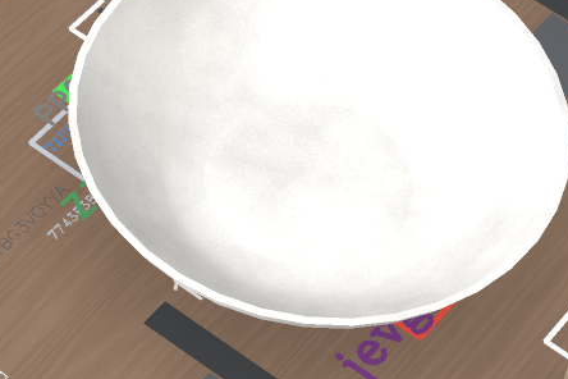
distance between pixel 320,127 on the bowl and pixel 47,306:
13 cm
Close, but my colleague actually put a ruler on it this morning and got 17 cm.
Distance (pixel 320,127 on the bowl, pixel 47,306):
17 cm
